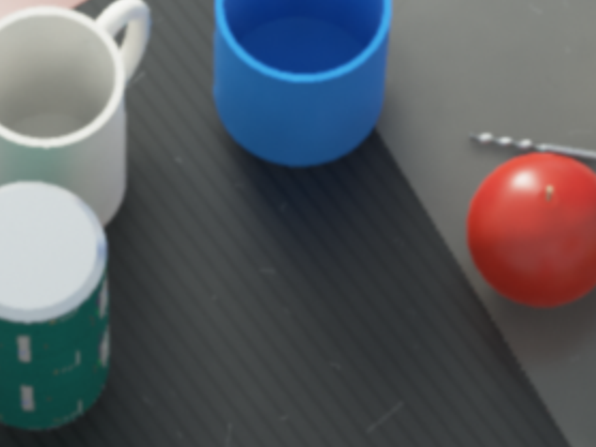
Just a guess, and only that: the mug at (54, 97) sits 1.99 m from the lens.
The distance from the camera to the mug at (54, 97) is 2.14 m.
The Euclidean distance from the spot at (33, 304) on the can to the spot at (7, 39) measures 0.15 m.
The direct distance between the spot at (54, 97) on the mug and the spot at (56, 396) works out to 0.16 m.
